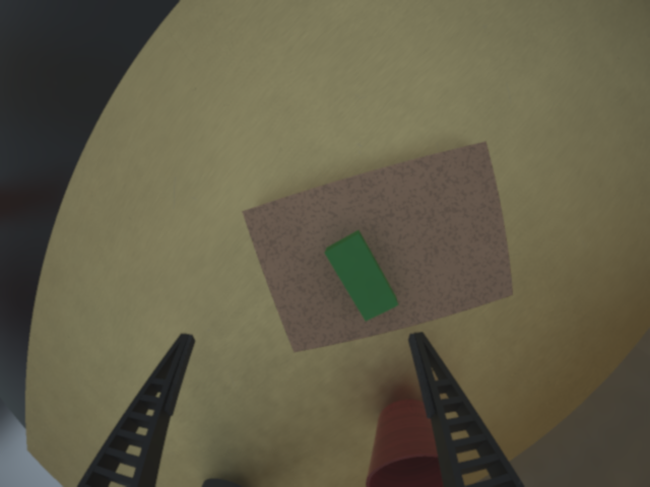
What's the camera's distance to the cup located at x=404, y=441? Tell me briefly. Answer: Close to 206 mm.
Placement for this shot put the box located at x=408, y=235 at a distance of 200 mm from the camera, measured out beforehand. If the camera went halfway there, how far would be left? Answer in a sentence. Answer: That would be 100 mm.
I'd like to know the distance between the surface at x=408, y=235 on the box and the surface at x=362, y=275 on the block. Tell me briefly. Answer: 41 mm
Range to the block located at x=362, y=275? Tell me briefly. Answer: 194 mm.
